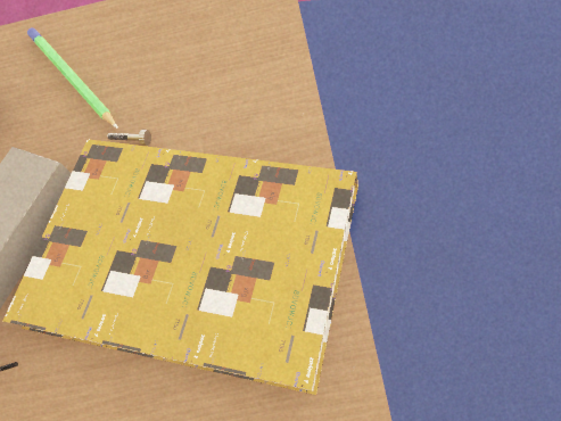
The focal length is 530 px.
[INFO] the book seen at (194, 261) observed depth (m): 0.325
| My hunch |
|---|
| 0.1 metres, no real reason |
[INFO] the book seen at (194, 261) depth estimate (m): 0.325
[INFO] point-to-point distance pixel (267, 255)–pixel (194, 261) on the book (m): 0.045
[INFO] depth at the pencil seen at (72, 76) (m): 0.43
